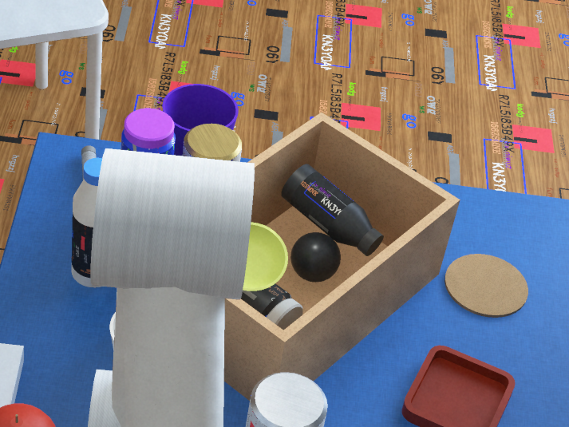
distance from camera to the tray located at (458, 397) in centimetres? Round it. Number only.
148
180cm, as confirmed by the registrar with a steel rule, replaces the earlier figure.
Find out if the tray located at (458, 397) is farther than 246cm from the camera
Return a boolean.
False
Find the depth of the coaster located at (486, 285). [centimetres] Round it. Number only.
195
